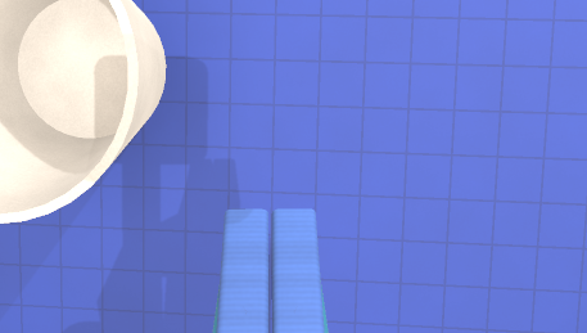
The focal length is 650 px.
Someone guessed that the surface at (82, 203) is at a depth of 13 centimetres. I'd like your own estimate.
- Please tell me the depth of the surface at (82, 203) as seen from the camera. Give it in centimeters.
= 27.9
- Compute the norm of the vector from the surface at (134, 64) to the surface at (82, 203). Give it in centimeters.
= 11.2
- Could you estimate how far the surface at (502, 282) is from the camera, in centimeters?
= 27.1
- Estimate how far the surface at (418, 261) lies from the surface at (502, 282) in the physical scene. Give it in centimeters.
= 3.6
